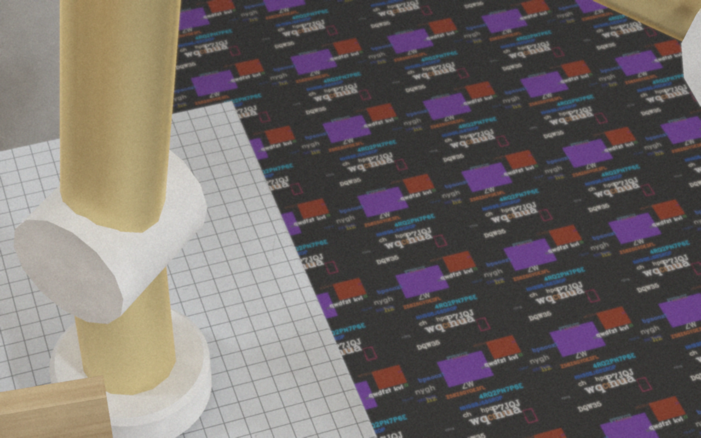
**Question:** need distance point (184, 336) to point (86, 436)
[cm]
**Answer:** 33.8 cm

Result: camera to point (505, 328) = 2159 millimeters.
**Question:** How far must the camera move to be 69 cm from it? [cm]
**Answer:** 146.9 cm

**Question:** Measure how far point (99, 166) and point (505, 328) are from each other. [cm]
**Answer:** 125.6 cm

